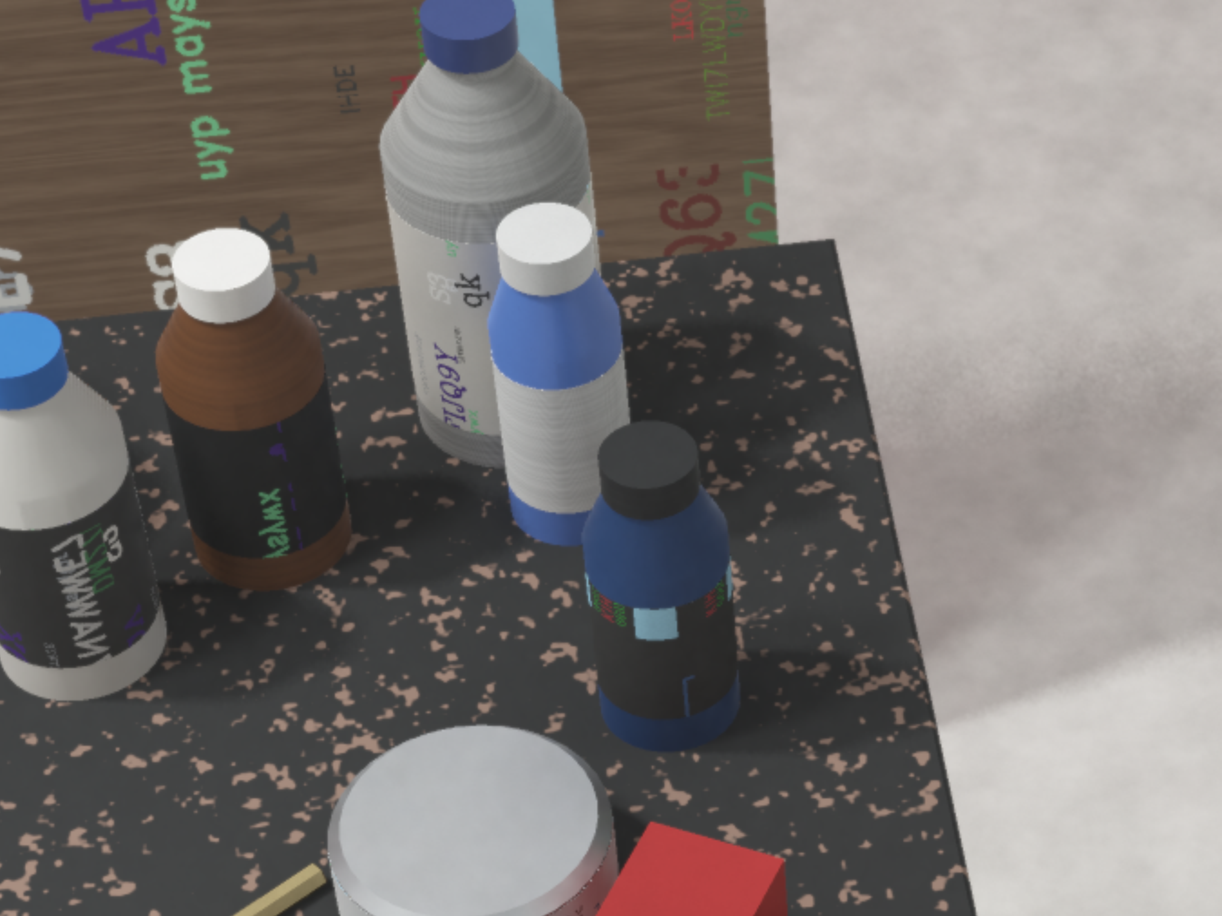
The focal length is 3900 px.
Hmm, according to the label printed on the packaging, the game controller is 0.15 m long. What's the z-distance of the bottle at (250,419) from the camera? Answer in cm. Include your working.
True size ≈ 5.1 cm
Edge pixels: (168, 425), (328, 393)
Apparent size = √((328 - 168)² + (425 - 393)²) = 163 px
Distance = focal length · true size / apparent size = 3900 · 5.1 / 163 = 122.0 cm
